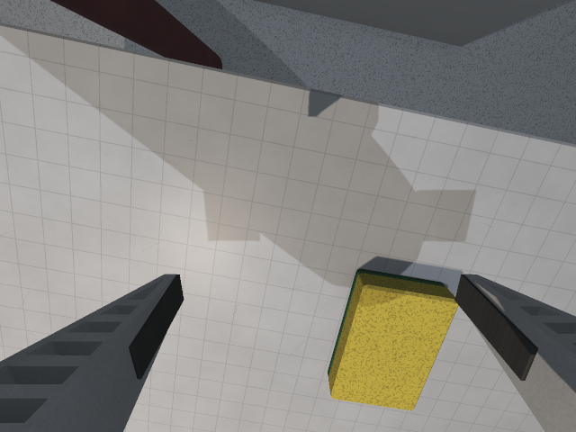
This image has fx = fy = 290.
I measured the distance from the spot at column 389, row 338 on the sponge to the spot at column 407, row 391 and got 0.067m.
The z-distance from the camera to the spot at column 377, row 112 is 0.232m.
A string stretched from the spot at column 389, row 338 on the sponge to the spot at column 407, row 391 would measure 0.067m.
